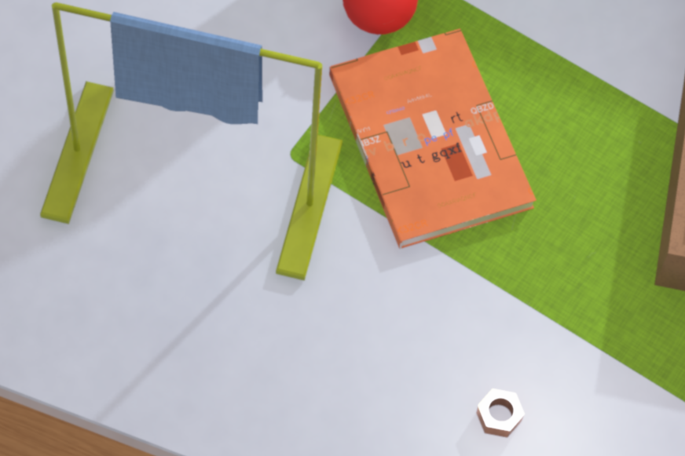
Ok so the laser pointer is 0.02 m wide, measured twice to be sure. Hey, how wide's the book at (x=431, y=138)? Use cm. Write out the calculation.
Depth ≈ 210.3 cm
Edges: (365, 164), (496, 111)
Span in pixels = √((496 - 365)² + (164 - 111)²) = 141 px
Focal length ≈ 2060 px
True span = depth × span in pixels / focal length = 210.3 × 141 / 2060 = 14.4 cm
